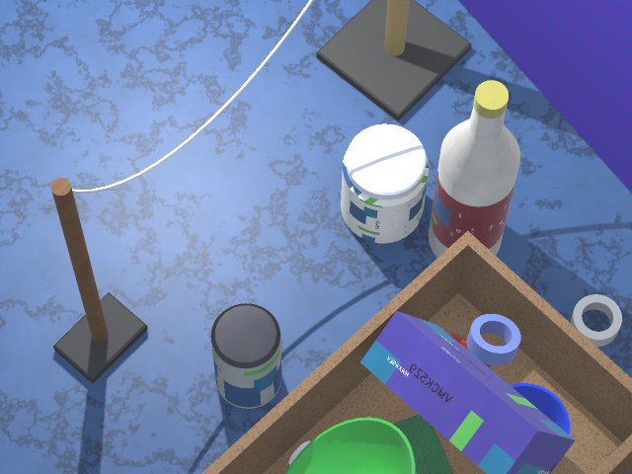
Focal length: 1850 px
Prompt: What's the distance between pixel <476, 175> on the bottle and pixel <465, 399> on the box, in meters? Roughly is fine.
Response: 0.2 metres.

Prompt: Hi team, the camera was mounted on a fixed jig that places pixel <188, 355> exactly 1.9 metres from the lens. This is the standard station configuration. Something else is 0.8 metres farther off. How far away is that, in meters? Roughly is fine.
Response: 2.7 metres.

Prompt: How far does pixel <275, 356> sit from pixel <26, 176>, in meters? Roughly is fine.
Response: 0.4 metres.

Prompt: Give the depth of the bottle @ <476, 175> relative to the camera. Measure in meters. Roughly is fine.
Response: 1.8 metres.

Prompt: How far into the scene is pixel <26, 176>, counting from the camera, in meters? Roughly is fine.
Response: 2 metres.

